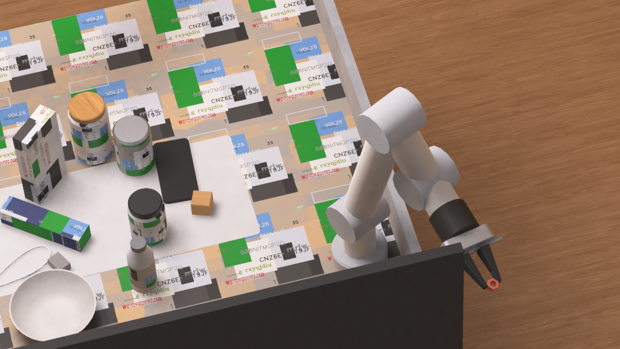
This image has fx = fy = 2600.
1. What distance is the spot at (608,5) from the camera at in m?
6.3 metres
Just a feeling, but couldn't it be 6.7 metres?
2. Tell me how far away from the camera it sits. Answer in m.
6.3 metres
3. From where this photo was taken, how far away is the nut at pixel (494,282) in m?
4.6 metres
